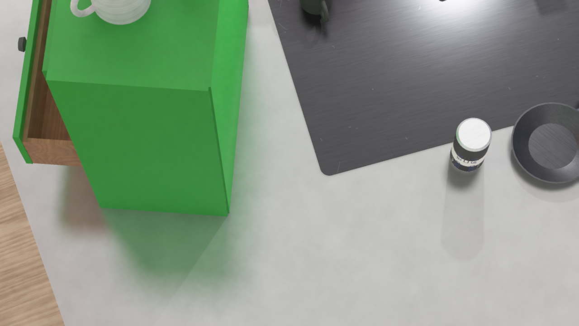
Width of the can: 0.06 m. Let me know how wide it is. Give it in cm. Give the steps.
Real size ≈ 6.0 cm (your figure)
So the width is 6.0 cm.
